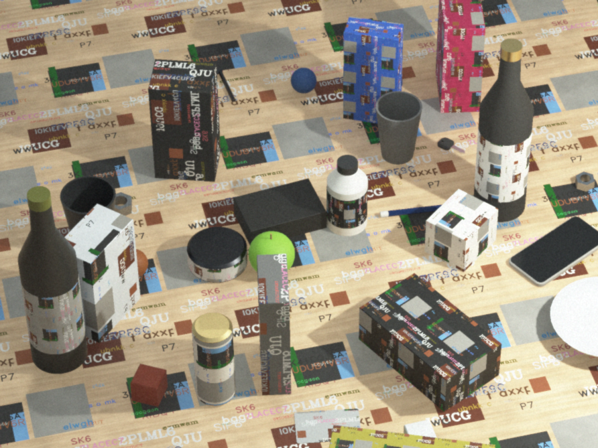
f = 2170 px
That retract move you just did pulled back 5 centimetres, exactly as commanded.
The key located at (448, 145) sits 325 centimetres from the camera.
